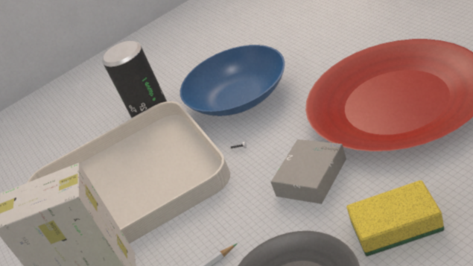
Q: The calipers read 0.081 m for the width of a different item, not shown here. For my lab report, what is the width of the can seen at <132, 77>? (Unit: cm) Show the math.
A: Depth ≈ 102.3 cm
Edges: (115, 86), (151, 67)
Size in the image = √((151 - 115)² + (86 - 67)²) = 41 px
Focal length ≈ 650 px
Real size = depth × size in the image / focal length = 102.3 × 41 / 650 = 6.5 cm
